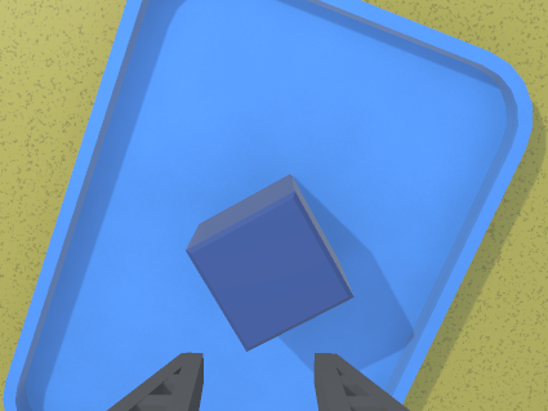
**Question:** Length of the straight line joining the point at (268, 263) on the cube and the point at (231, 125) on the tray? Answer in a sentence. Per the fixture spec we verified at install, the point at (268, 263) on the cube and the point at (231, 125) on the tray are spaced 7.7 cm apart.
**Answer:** A straight line from the point at (268, 263) on the cube to the point at (231, 125) on the tray would be 7.7 cm long.

